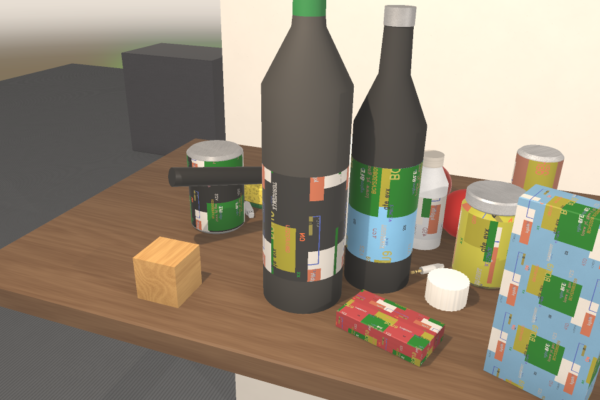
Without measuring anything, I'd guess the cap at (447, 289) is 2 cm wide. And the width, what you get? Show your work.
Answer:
Distance from the camera ~ 58.0 cm
Opposite edges: (426, 286), (468, 292)
Size in pixels = sqrt((468 - 426)**2 + (292 - 286)**2) = 42 px
Focal length ~ 540 px
Physical size = distance from the camera * size in pixels / focal length = 58.0 * 42 / 540 = 4.5 cm
